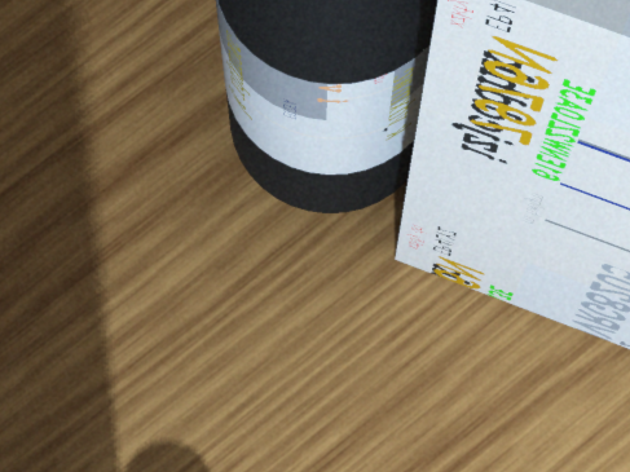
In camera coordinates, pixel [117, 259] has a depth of 60.6 cm.
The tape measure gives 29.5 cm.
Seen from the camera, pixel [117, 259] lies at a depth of 29.5 cm.
